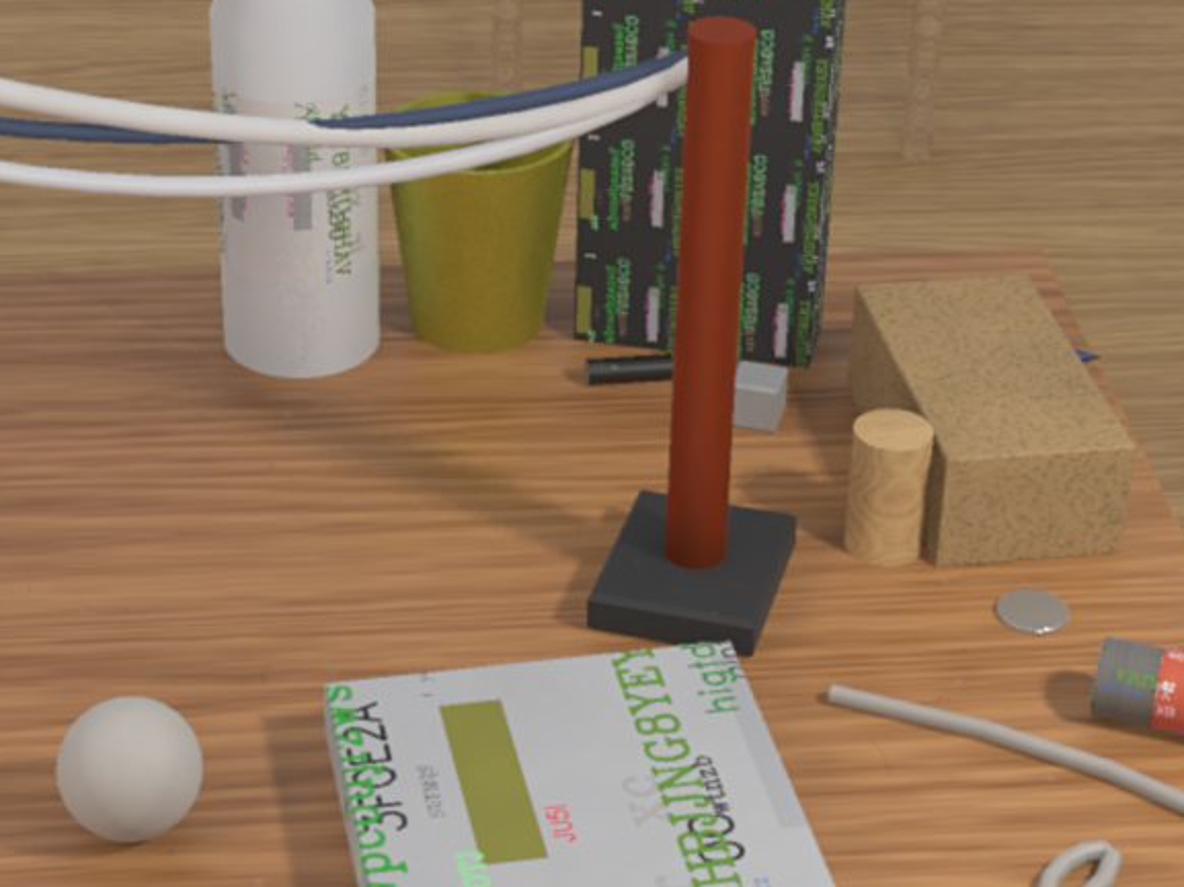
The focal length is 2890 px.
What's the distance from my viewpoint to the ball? 33 in
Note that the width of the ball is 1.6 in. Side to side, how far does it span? 1.6 in
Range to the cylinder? 38.1 in
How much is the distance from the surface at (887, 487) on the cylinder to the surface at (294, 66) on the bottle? 10.1 in
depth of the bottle 39.9 in
